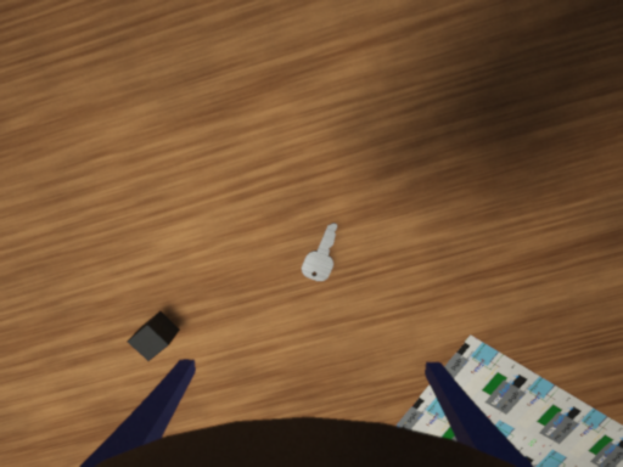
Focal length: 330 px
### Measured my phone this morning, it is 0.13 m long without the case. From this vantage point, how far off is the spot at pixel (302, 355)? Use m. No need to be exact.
Approx. 0.24 m.

